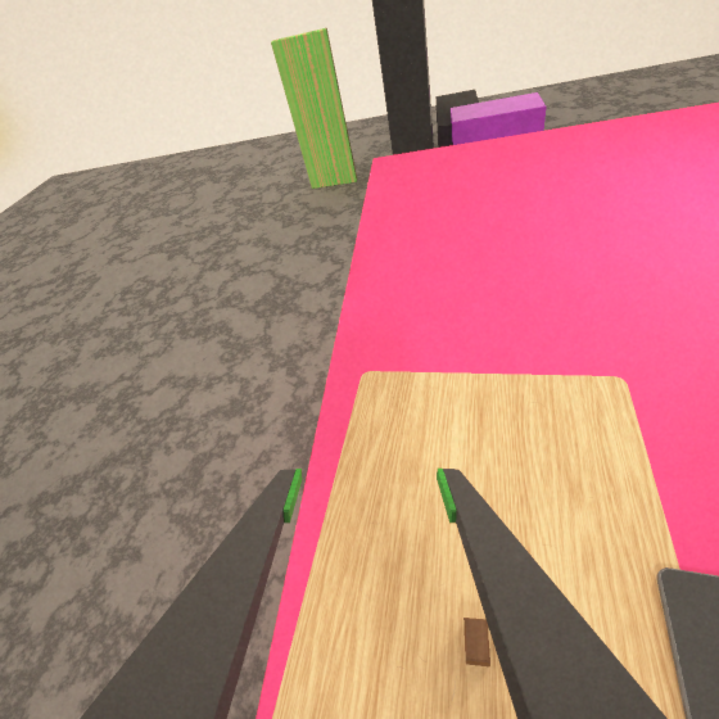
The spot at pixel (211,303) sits 240.8 cm from the camera.
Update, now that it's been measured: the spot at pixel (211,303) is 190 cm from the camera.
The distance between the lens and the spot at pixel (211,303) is 190 cm.
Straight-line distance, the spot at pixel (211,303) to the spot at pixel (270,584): 127.9 cm.
